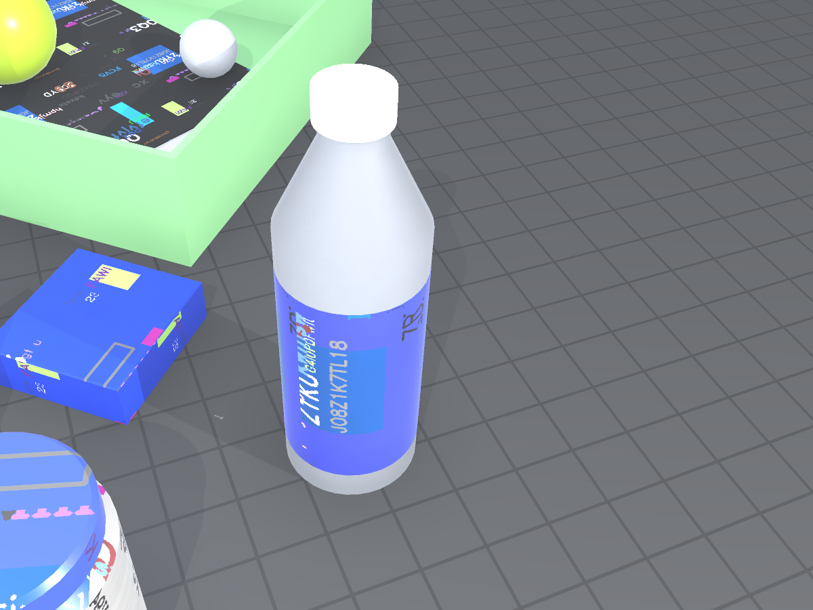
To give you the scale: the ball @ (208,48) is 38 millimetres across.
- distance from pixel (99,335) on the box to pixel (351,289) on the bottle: 175 millimetres
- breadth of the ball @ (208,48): 38 millimetres
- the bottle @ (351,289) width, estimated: 59 millimetres
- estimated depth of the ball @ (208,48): 602 millimetres
